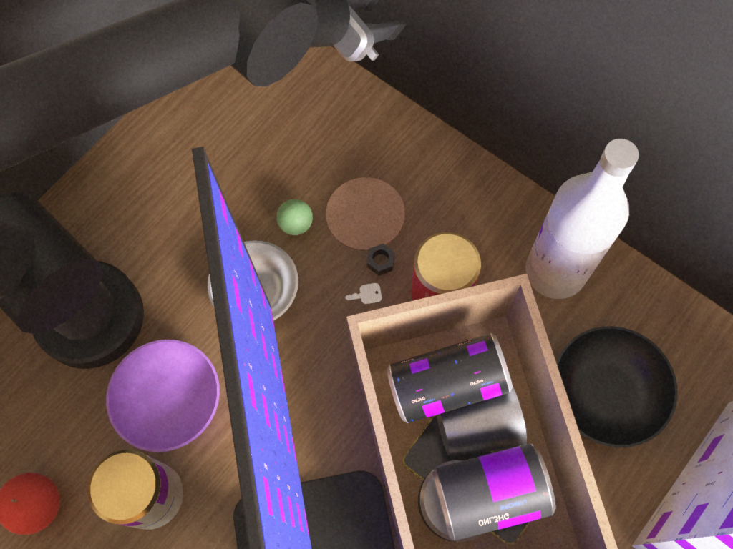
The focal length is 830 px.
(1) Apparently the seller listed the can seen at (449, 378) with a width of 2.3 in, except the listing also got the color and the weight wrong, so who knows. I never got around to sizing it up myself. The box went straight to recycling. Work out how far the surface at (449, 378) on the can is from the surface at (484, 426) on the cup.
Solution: About 2.9 in.
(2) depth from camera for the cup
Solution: About 34.9 in.
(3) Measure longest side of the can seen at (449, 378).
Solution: About 4.8 in.
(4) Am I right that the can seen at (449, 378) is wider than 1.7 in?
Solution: Yes.
